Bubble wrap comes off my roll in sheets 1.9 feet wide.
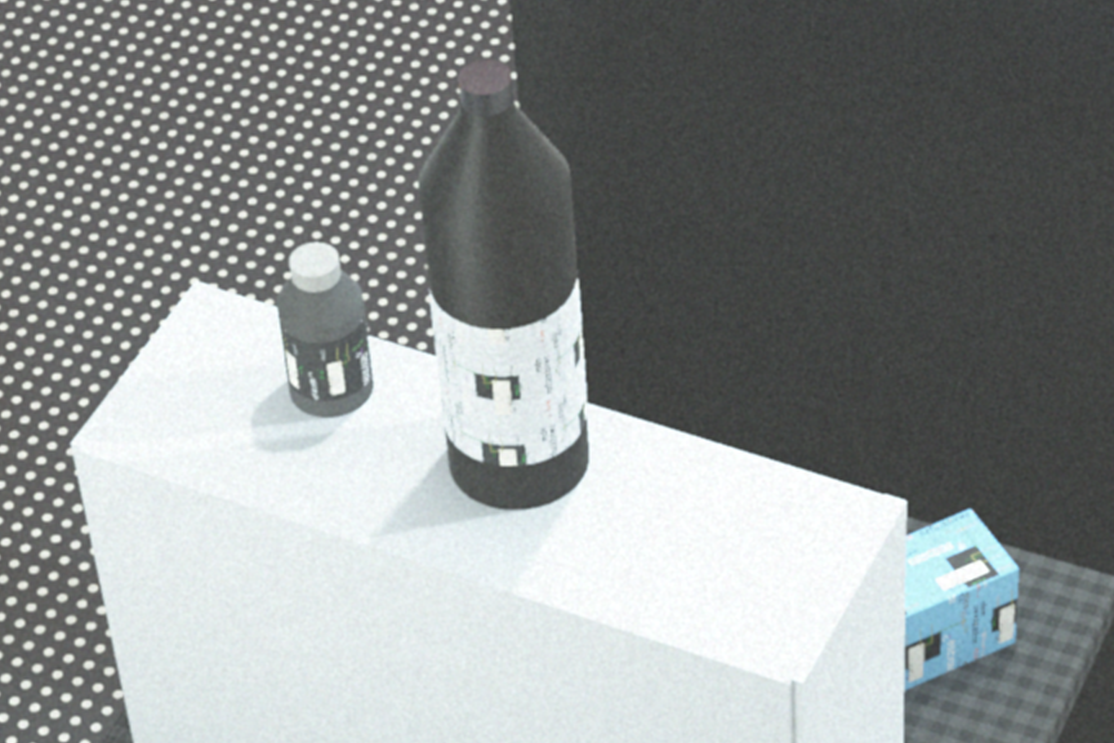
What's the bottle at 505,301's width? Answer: Close to 0.3 feet.
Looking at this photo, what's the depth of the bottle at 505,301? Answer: It's about 7.5 feet away.
